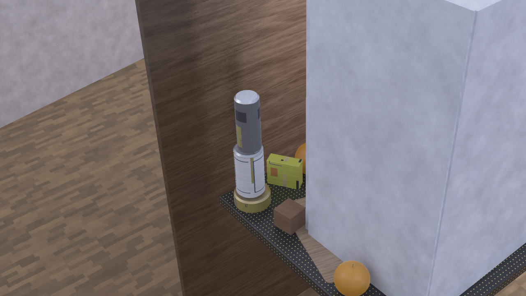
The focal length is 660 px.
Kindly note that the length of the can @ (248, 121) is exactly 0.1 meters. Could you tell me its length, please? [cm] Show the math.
Physical span = 10.0 cm (given)
So the length is 10.0 cm.
